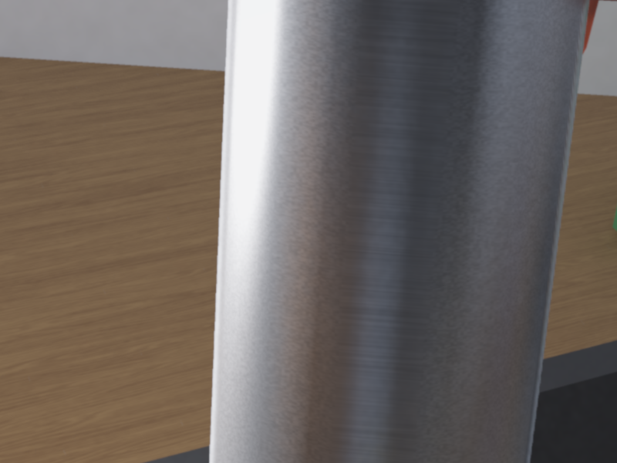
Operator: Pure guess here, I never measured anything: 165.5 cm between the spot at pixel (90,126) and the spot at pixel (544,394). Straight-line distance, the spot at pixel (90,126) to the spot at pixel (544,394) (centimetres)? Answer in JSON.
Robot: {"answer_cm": 227.7}
